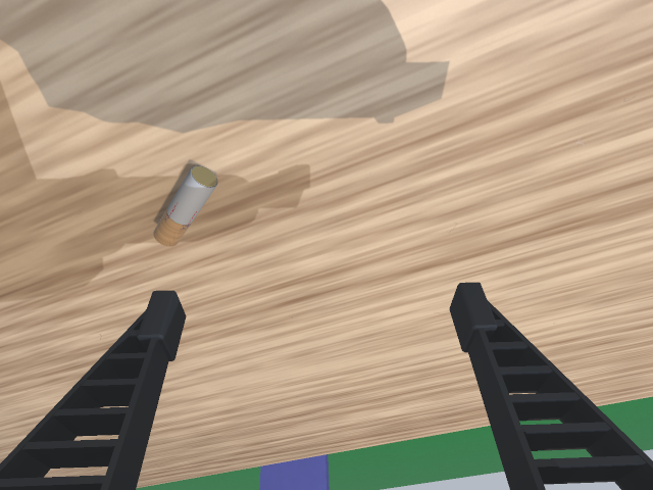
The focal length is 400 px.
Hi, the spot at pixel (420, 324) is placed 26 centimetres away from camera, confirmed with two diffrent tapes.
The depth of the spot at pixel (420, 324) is 26 centimetres.
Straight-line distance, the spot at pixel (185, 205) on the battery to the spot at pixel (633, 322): 29.1 centimetres.
